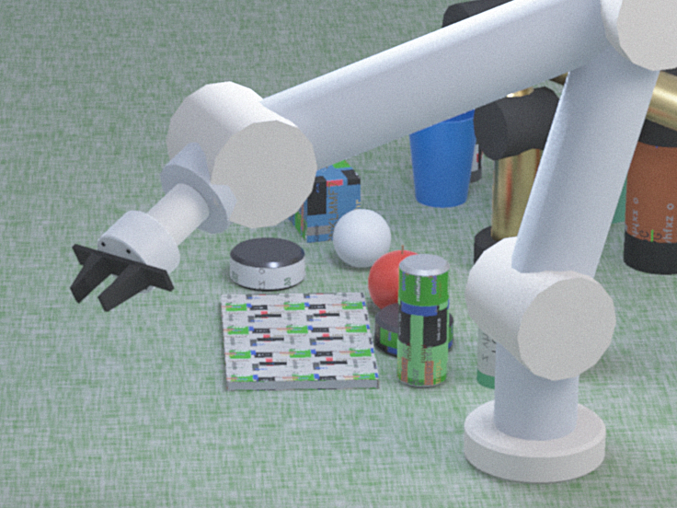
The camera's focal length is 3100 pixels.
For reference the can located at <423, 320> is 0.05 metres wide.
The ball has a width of 0.06 metres.
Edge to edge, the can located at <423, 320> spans 0.05 metres.
